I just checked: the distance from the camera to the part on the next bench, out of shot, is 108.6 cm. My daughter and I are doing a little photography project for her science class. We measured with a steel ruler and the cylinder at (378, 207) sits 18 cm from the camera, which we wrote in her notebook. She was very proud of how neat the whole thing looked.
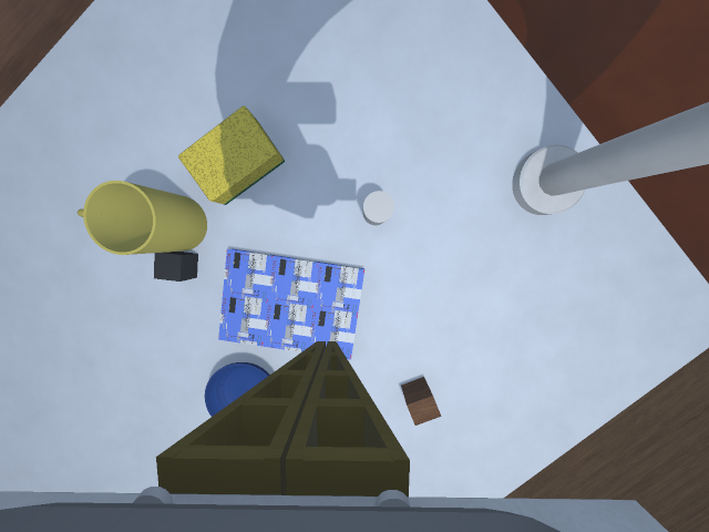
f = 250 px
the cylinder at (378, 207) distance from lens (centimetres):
18
